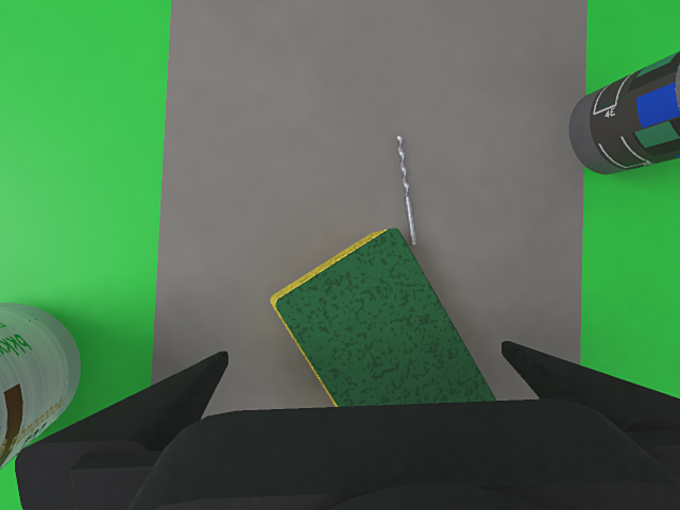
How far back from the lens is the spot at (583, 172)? It's roughly 254 mm from the lens.
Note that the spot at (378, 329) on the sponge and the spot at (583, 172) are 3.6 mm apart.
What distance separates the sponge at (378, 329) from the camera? It's roughly 188 mm from the lens.
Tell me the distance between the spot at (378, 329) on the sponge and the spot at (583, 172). That 3.6 mm doesn't fit this picture. I'd estimate 163 mm.
